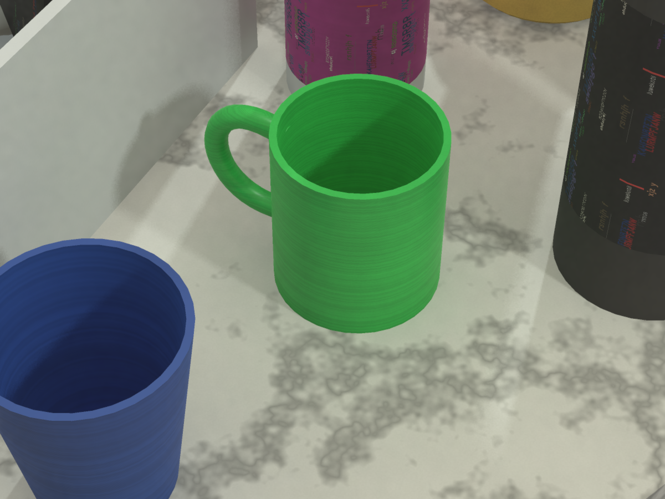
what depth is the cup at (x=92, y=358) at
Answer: 0.549m
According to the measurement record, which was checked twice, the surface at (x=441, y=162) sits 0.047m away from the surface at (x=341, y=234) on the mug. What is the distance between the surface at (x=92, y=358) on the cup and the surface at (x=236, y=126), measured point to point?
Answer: 0.113m
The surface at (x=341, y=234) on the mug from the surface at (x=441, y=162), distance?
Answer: 0.047m
